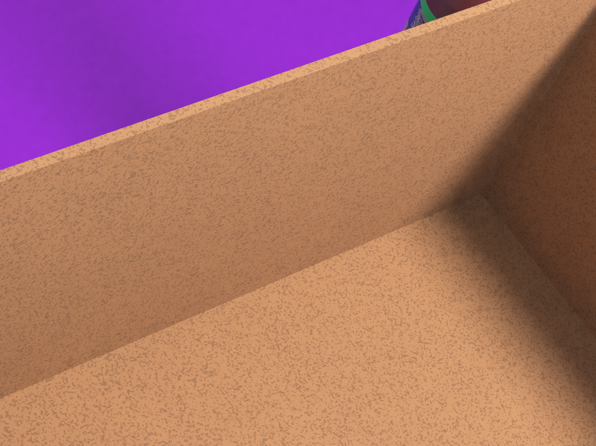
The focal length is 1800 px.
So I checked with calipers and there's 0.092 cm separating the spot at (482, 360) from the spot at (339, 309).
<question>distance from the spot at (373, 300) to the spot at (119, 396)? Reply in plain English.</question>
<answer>Around 0.177 m, point to point.</answer>
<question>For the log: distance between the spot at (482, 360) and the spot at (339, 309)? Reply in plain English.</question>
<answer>Roughly 0.092 m. The 0.092 cm figure must have the wrong number or unit.</answer>
